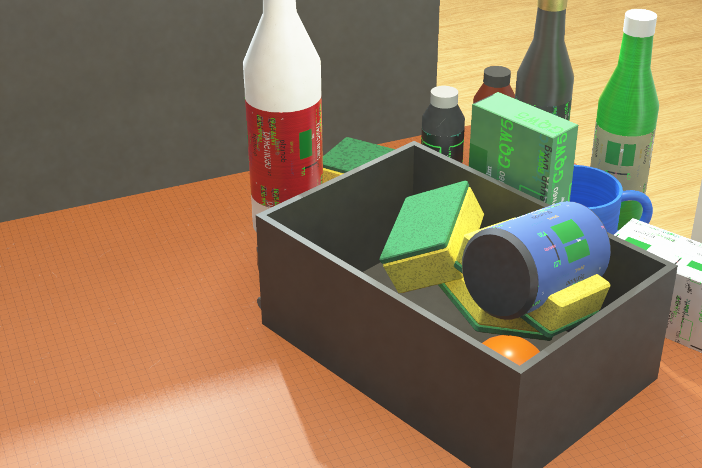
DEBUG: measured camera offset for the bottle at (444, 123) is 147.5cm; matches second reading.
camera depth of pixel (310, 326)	119.4cm
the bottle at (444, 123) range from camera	147.5cm
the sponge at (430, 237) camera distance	114.7cm
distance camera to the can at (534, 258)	102.8cm
